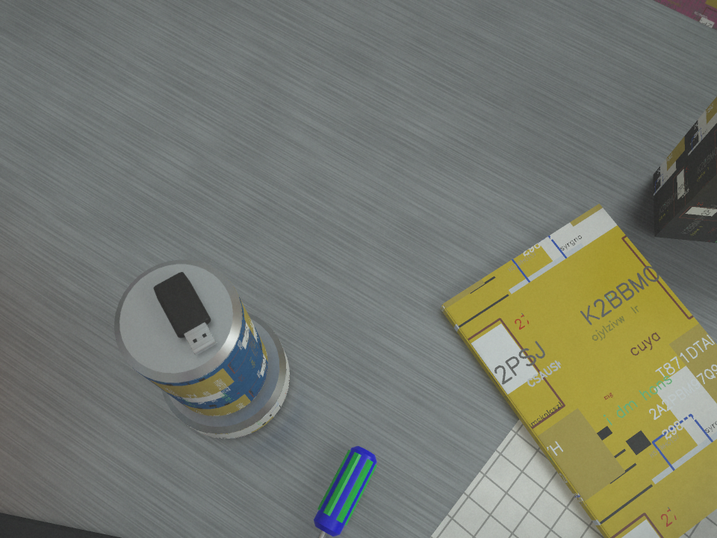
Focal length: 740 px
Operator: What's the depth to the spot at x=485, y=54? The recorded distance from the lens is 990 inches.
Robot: I think there's been a mix-up: it looks like 24.4 inches, not 990 inches.
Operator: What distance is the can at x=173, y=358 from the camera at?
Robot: 14.7 inches
